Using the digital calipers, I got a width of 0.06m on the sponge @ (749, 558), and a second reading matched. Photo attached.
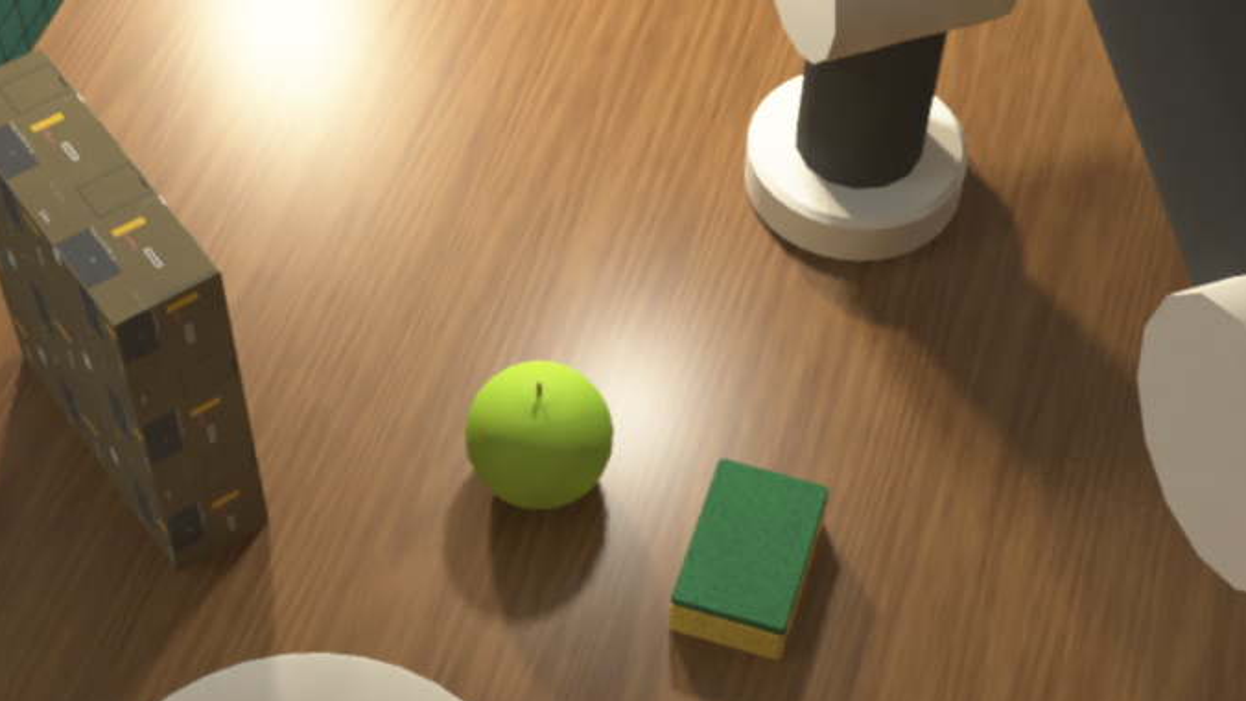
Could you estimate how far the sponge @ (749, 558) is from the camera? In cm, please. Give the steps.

True span ≈ 6.0 cm (as stated)
Endpoints: (692, 540), (805, 575)
Apparent span = √((805 − 692)² + (575 − 540)²) = 118 px
Focal length ≈ 2160 px
Distance = focal length × true span ÷ apparent span = 2160 × 6.0 ÷ 118 = 109.8 cm
